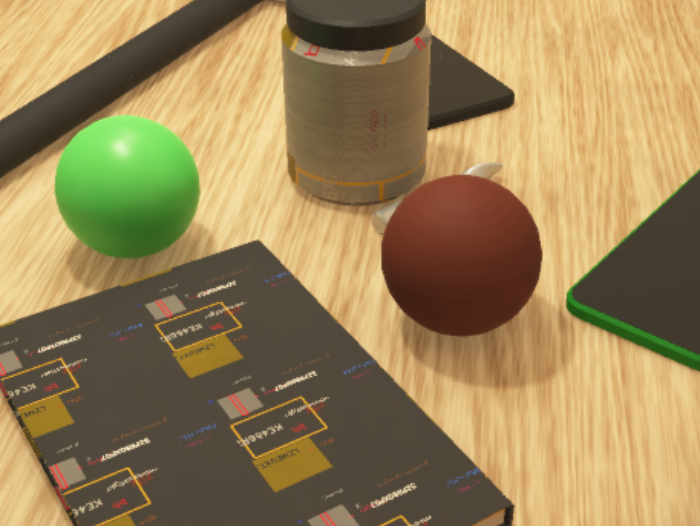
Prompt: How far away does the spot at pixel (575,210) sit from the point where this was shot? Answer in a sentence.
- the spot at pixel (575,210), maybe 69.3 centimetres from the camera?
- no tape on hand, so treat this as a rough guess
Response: The z-distance from the camera to the spot at pixel (575,210) is 57 centimetres.

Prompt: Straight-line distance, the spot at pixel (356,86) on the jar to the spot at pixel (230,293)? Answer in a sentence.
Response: The Euclidean distance from the spot at pixel (356,86) on the jar to the spot at pixel (230,293) measures 11.7 centimetres.

